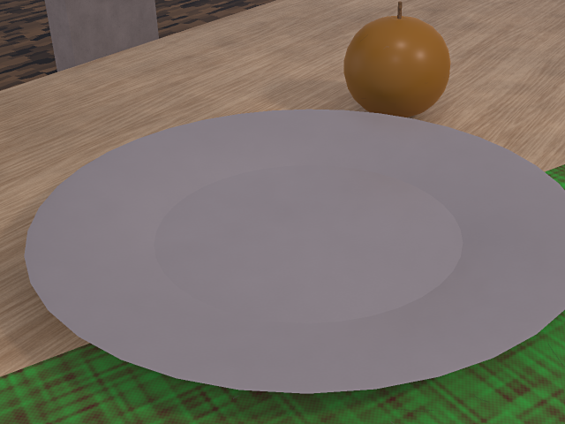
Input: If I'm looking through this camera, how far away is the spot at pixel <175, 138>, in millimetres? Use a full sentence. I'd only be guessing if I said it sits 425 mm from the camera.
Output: Along the camera's viewing axis, the spot at pixel <175, 138> is 415 mm out.
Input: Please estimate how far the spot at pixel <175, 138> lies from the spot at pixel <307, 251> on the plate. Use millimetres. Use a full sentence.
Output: The distance from the spot at pixel <307, 251> on the plate to the spot at pixel <175, 138> is 128 mm.
